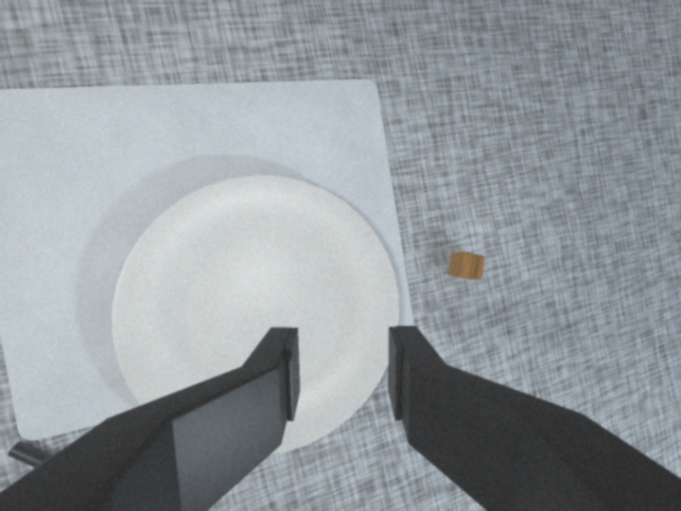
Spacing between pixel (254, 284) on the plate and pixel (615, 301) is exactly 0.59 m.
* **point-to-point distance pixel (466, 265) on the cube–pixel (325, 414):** 0.27 m
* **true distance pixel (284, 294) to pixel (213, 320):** 0.09 m
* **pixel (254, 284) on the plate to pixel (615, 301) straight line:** 0.59 m
